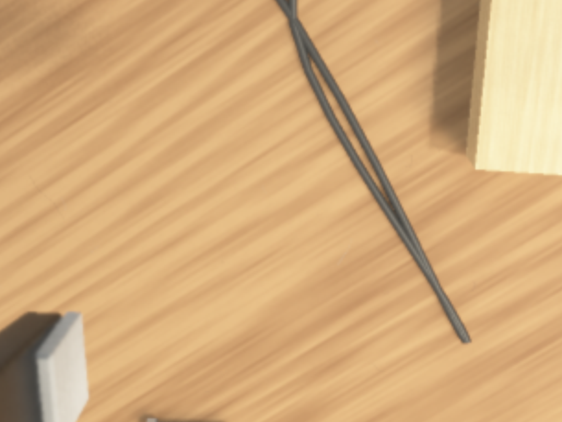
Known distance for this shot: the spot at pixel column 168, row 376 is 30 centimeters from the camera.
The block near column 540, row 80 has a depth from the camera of 24.5 centimeters.
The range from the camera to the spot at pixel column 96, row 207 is 28.7 centimeters.
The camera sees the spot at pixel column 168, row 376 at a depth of 30 centimeters.
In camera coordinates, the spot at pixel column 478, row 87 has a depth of 25.6 centimeters.
